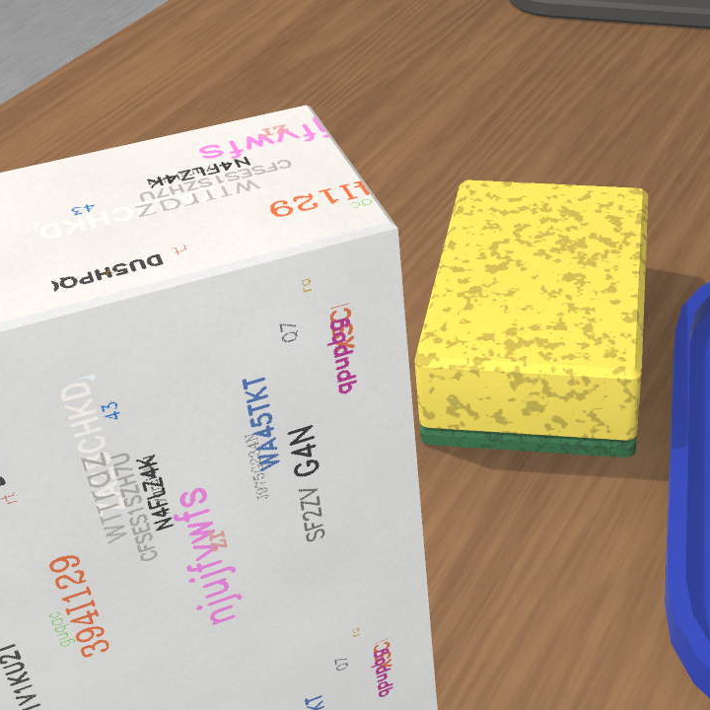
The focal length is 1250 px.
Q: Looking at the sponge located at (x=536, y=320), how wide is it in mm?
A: 63 mm.
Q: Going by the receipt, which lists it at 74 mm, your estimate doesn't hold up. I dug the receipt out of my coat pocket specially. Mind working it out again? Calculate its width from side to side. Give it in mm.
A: 74 mm.
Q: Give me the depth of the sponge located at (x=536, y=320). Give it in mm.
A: 427 mm.
